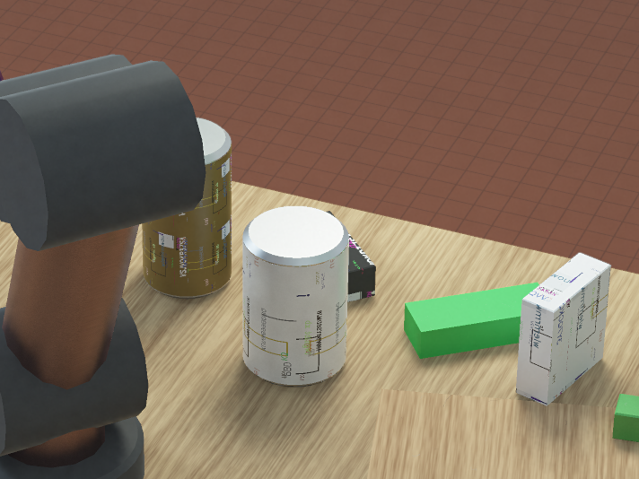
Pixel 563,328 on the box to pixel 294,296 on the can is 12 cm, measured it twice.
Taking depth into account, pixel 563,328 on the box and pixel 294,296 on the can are 12 cm apart.
